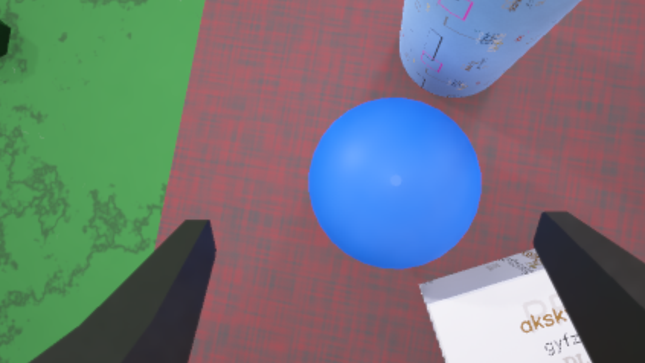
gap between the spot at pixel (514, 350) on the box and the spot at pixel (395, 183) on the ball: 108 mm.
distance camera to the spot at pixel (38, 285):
287 mm
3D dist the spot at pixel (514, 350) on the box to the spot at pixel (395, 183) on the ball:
108 mm
